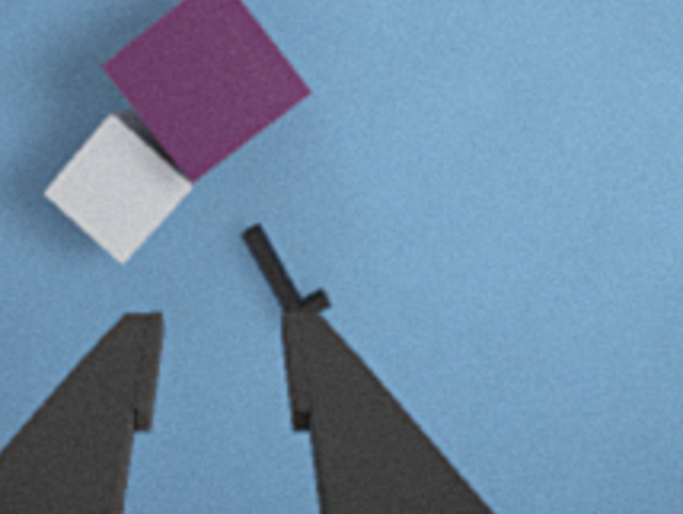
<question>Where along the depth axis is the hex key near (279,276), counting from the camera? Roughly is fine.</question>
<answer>Around 12 inches.</answer>
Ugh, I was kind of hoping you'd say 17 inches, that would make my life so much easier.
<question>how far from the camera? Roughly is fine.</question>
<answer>That's 12 inches.</answer>
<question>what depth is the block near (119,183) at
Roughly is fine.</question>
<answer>Maybe 10 inches.</answer>
